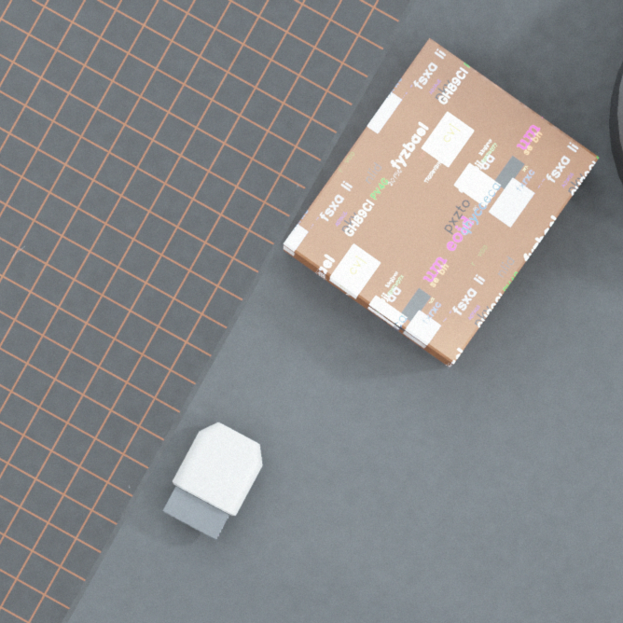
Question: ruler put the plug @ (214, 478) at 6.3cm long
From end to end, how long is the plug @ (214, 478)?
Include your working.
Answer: Actual size = 6.3 cm, as given
Answer: 6.3 cm
